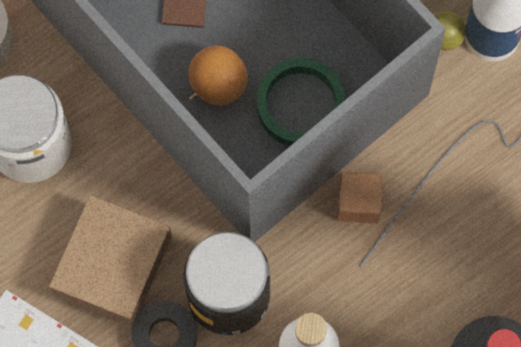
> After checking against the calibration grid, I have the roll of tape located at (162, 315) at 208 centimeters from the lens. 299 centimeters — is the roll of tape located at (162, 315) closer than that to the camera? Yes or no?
Yes.
